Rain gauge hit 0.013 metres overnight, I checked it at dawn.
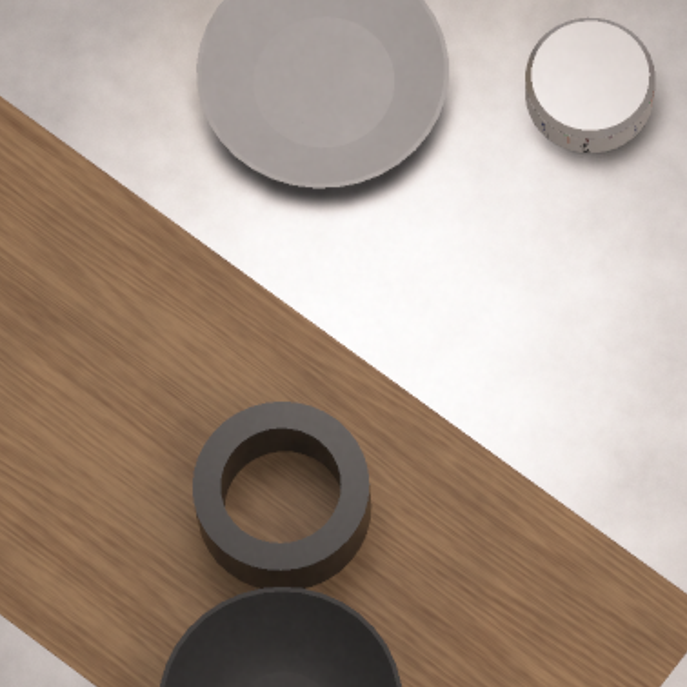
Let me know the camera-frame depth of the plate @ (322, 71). 3.06 metres
